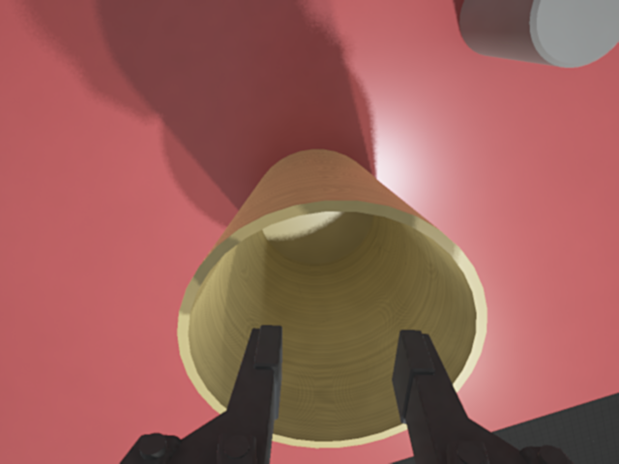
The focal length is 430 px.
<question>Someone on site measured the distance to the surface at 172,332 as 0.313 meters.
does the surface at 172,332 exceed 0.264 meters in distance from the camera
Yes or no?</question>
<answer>Yes</answer>
